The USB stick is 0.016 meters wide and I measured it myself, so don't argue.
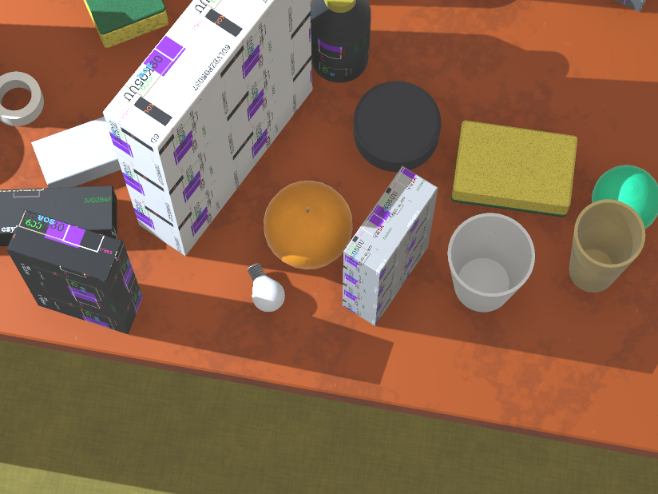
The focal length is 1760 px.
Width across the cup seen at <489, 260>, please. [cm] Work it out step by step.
Depth ≈ 161.7 cm
Edges: (455, 291), (521, 225)
Apparent size = √((521 − 455)² + (291 − 225)²) = 93 px
True size = depth × apparent size ÷ focal length = 161.7 × 93 ÷ 1760 = 8.5 cm
